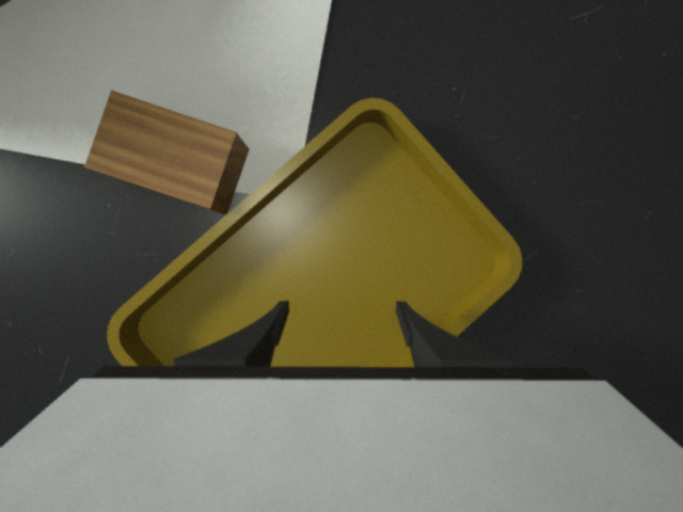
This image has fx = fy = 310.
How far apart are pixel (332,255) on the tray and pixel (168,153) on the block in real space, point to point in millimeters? Roughly 90 mm in a straight line.
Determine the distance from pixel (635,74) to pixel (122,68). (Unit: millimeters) 278 mm or so.
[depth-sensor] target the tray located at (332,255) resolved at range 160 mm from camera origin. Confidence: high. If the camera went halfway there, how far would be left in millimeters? That comes to 80 mm.
